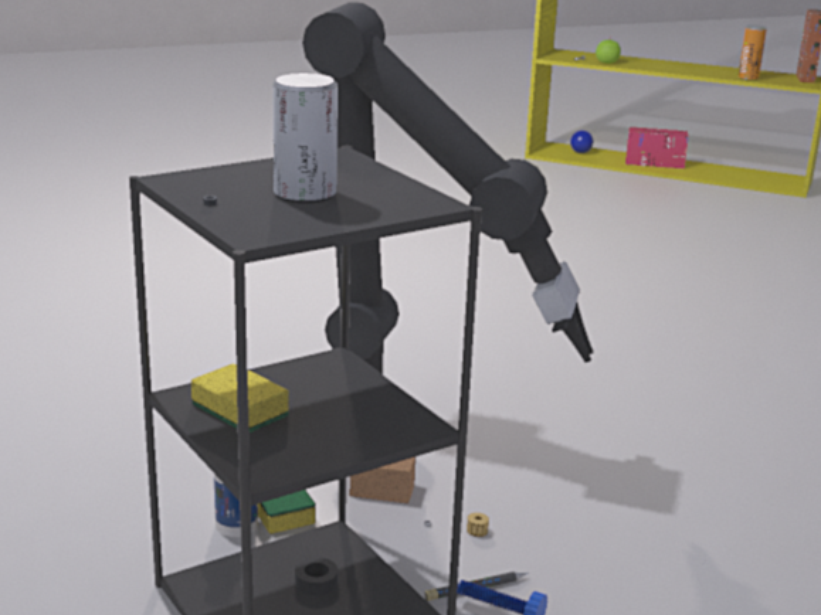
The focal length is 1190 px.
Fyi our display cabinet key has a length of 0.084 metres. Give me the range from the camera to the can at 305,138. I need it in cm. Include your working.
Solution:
True size ≈ 13.1 cm
Opposite edges: (304, 74), (304, 203)
Size in pixels = 203 - 74 = 129 px
Depth = focal length · true size / size in pixels = 1190 · 13.1 / 129 = 120.8 cm
